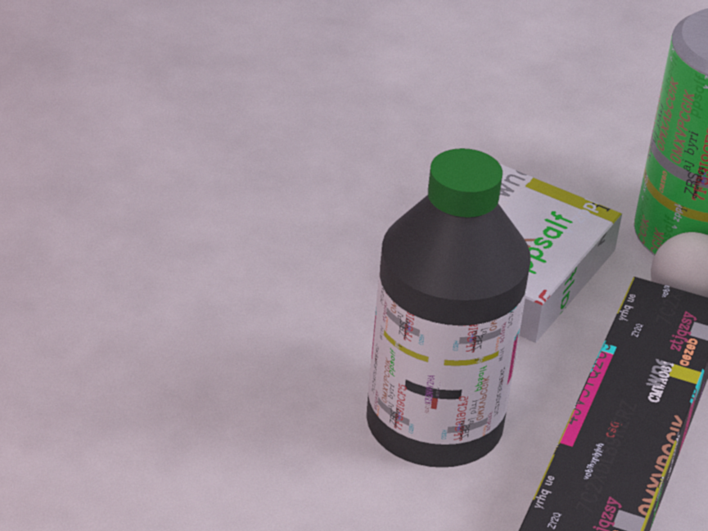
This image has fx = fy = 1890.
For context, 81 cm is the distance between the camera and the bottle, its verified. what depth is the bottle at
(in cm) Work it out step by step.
Depth ≈ 81.0 cm (from the question)
There's nothing to calculate: the depth is 81.0 cm.
